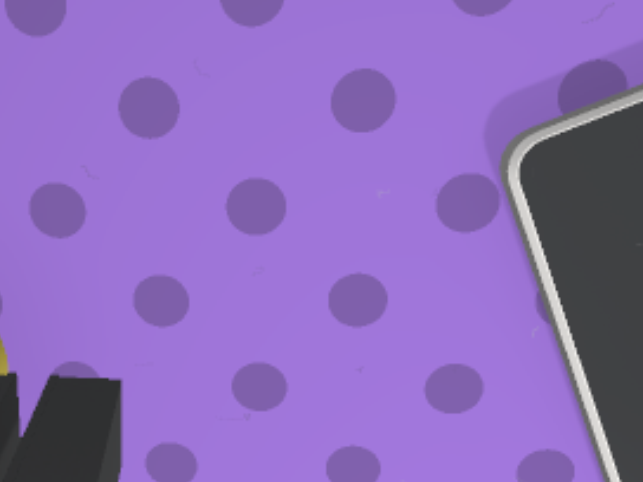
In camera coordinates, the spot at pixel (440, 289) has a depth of 0.18 m.
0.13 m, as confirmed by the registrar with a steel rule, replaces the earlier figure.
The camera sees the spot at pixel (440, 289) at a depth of 0.13 m.
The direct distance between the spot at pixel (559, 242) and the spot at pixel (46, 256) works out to 0.1 m.
